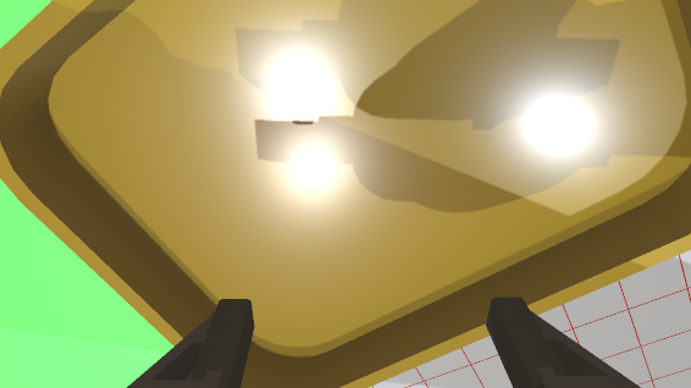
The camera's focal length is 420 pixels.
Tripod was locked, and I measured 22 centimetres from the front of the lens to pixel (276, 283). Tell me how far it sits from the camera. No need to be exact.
The depth is 22 centimetres.
